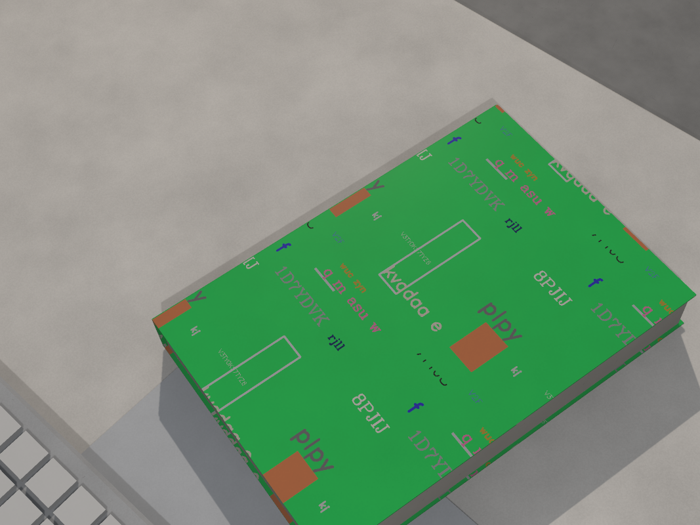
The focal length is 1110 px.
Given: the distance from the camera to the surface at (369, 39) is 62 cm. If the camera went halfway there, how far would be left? 31 cm
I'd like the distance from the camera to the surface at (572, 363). Around 48 cm
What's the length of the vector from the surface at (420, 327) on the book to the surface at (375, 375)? Around 3 cm
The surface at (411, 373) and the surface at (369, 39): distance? Around 22.2 cm
